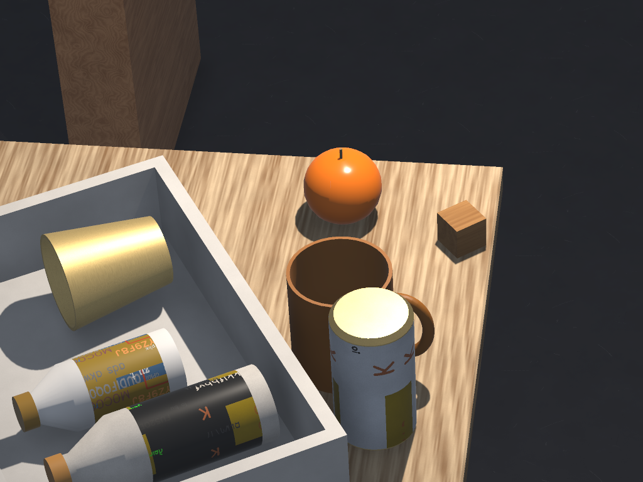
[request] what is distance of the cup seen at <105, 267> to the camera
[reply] Roughly 1.96 metres
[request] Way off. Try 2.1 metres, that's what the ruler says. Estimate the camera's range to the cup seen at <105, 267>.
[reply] 2.1 metres
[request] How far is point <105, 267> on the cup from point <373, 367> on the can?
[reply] Roughly 0.29 metres
